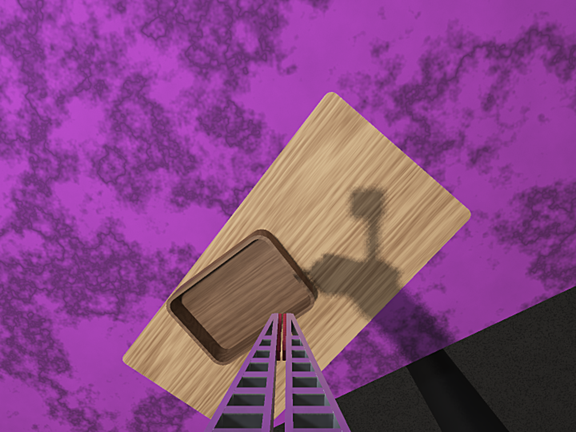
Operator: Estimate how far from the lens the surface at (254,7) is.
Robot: 0.286 m
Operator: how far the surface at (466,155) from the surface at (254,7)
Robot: 0.288 m
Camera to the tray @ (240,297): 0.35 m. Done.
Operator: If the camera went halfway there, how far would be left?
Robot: 0.175 m
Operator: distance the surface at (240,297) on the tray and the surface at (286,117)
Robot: 0.231 m
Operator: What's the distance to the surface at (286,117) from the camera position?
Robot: 0.308 m
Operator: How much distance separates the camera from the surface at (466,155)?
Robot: 0.312 m
